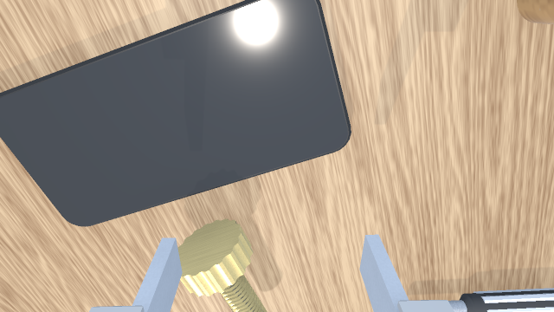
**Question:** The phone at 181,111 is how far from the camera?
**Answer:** 13.9 cm

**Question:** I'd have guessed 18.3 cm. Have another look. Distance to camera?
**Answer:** 13.9 cm

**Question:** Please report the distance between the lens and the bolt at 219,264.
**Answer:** 14.2 cm

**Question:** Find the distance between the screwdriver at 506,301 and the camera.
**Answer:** 19.2 cm

